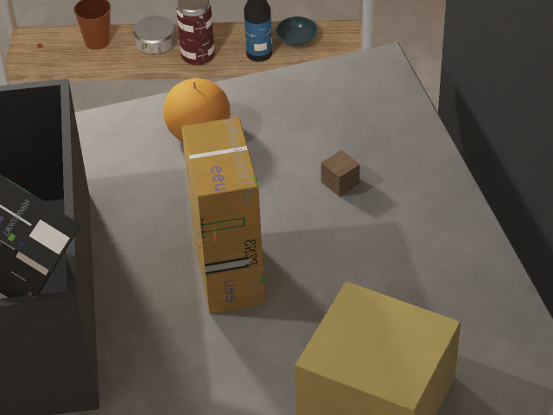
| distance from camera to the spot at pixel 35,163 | 5 feet |
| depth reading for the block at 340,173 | 5 feet |
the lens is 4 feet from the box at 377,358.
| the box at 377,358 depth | 4 feet |
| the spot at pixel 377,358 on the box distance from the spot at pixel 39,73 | 5 feet |
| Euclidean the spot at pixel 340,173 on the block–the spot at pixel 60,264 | 1 foot |
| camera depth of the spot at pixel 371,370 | 4 feet |
